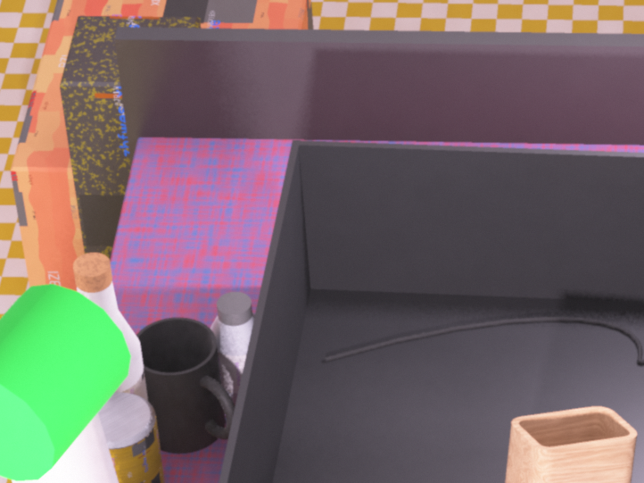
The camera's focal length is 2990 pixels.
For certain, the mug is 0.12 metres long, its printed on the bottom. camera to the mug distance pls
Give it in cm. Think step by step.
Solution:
True span = 12.0 cm (your figure)
Opposite edges: (169, 318), (202, 448)
Apparent span = sqrt((202 - 169)^2 + (448 - 318)^2) = 134 px
Depth = focal length * true span / apparent span = 2990 * 12.0 / 134 = 267.8 cm
